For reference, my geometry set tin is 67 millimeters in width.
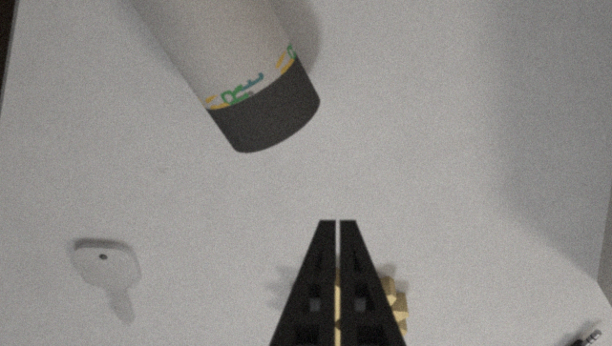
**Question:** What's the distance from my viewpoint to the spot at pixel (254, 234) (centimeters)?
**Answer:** 20.2

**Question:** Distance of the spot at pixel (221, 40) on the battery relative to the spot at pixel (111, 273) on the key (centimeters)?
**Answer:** 14.7

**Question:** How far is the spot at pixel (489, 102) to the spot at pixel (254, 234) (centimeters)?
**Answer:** 11.3

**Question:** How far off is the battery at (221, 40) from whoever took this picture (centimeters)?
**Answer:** 11.8

